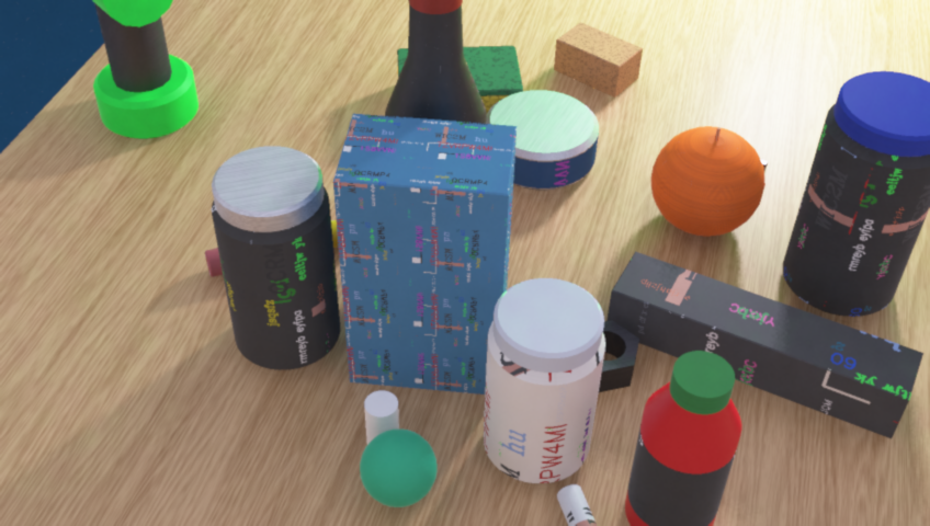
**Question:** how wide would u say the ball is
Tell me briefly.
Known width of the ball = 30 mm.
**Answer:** You said it's 30 mm.

